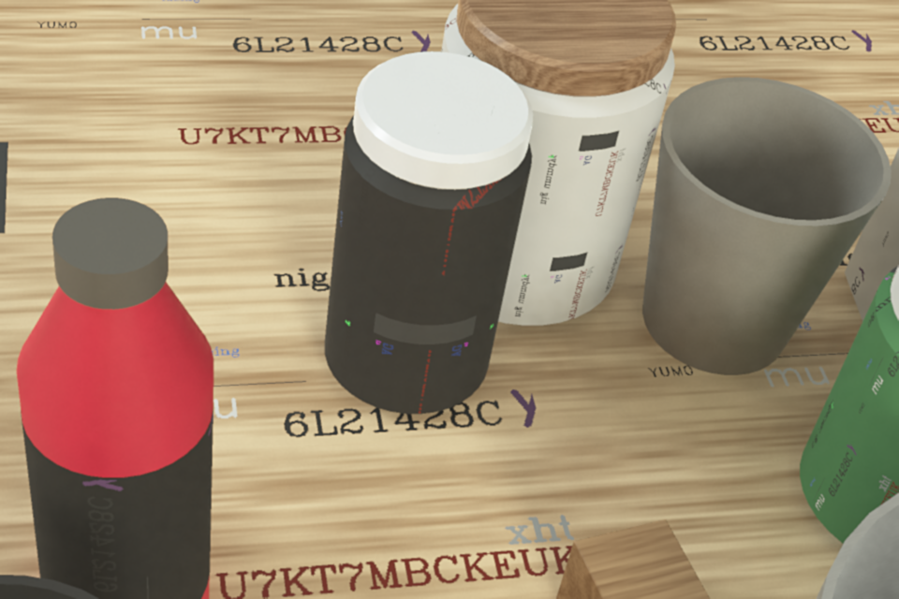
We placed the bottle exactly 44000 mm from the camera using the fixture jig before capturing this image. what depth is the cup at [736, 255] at about 564 mm
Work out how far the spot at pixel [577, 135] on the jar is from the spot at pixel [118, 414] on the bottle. about 218 mm
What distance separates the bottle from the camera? 44000 mm can't be right. It looks like about 408 mm.
